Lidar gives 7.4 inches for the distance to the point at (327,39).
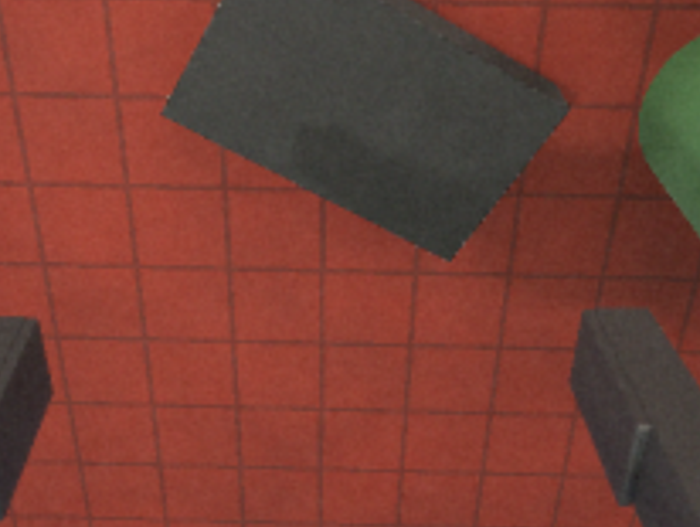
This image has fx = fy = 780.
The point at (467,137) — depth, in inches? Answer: 8 inches
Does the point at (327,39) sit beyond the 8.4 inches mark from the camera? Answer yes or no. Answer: no
